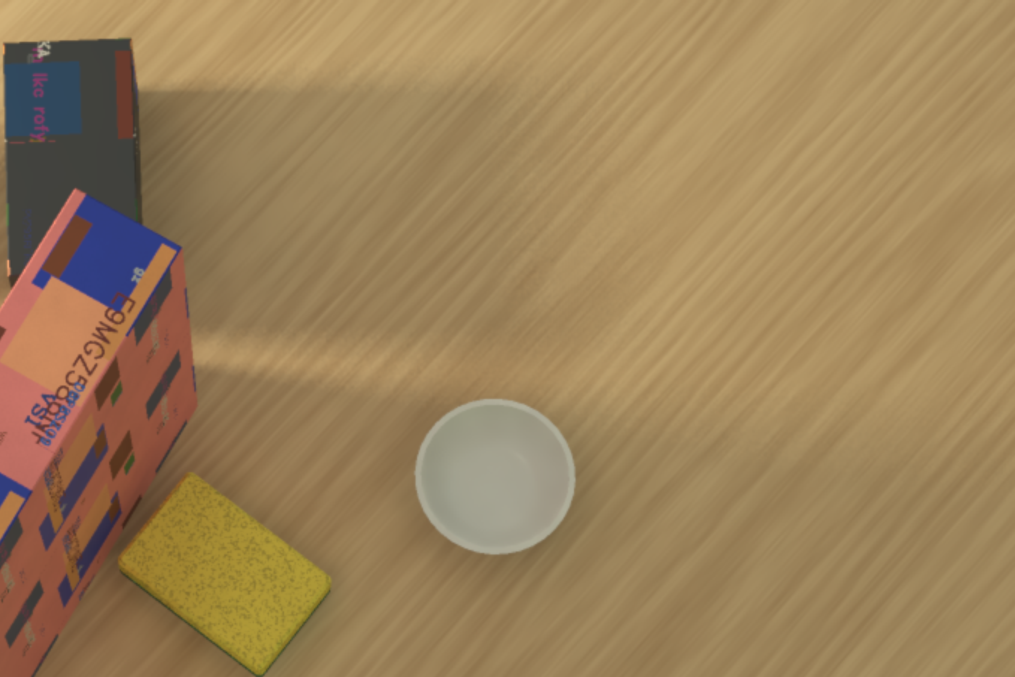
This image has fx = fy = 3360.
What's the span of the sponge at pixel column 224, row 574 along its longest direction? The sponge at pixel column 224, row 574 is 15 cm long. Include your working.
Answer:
Real size ≈ 15.0 cm (as stated)
Answer: 15.0 cm
